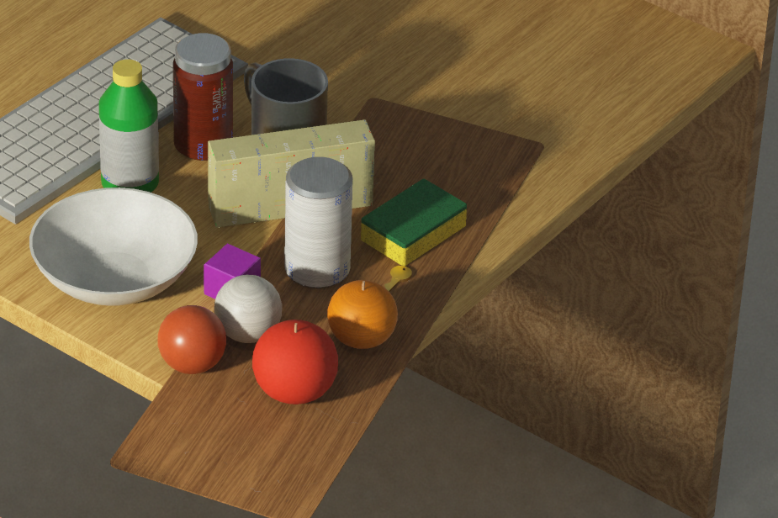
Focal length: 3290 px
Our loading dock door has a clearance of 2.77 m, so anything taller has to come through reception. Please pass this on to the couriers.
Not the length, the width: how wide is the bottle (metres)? about 0.06 m
